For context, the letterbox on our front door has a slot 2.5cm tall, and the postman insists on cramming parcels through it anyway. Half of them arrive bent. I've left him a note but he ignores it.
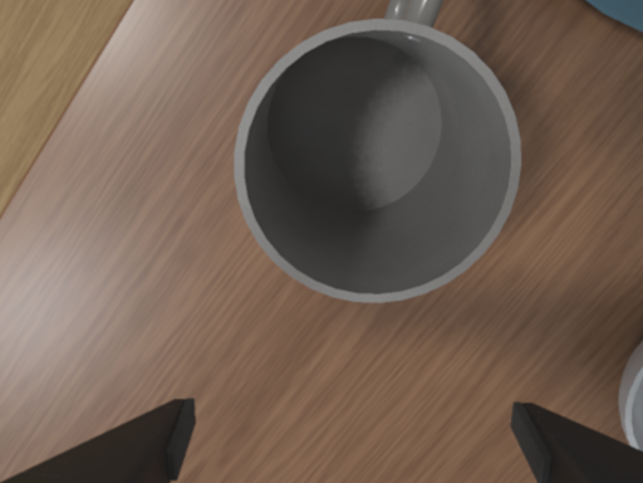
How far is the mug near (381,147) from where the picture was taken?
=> 28.4cm from the camera.
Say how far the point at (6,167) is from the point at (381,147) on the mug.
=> Roughly 115.2cm in a straight line.
